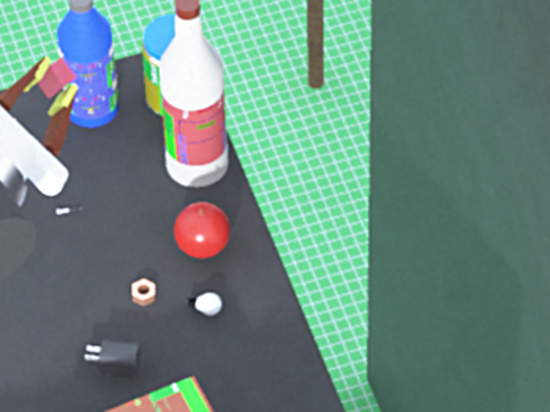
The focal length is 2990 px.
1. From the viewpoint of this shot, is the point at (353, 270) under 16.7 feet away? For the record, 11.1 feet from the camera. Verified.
Yes.
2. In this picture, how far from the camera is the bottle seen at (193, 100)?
Approx. 8.3 feet.
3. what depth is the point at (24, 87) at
Approx. 7.7 feet.
